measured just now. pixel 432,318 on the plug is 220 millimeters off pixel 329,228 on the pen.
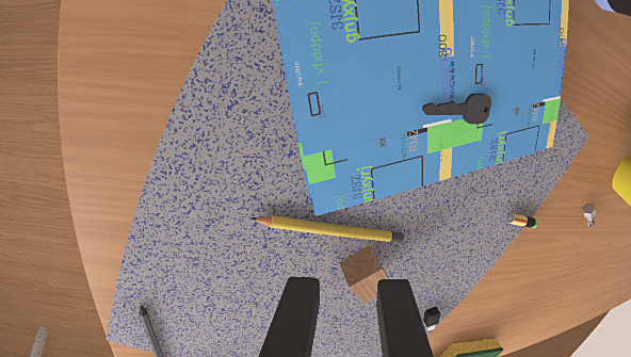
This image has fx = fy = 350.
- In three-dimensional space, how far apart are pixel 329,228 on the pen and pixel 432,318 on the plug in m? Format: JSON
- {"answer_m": 0.22}
